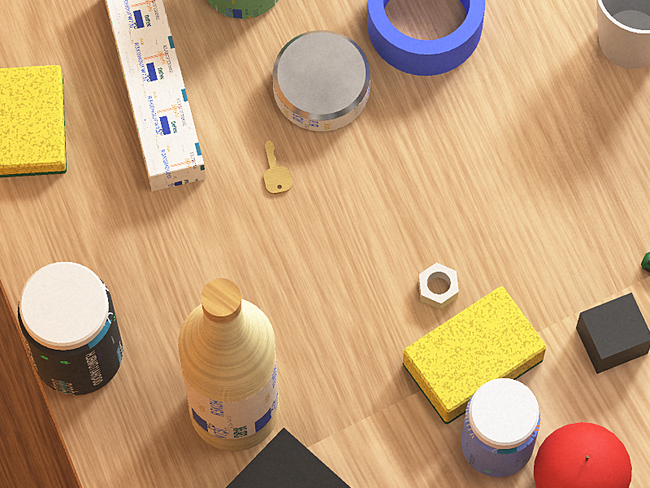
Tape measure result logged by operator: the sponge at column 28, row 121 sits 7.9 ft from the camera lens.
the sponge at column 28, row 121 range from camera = 7.9 ft
